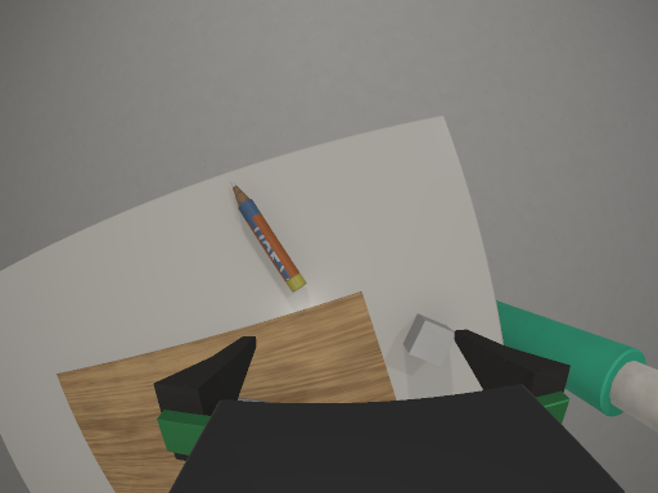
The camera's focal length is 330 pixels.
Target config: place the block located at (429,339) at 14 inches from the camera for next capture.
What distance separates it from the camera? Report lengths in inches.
10 inches
